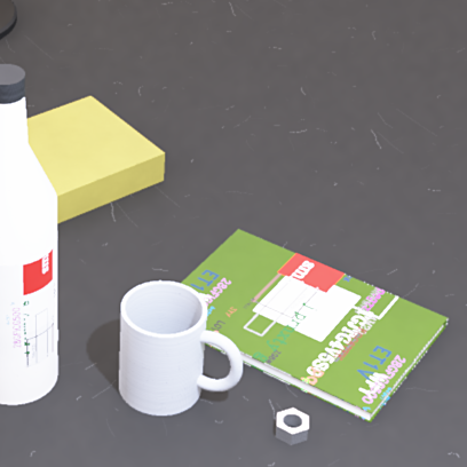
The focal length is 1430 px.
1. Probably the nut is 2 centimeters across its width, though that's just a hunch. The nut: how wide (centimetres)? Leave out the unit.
2.5
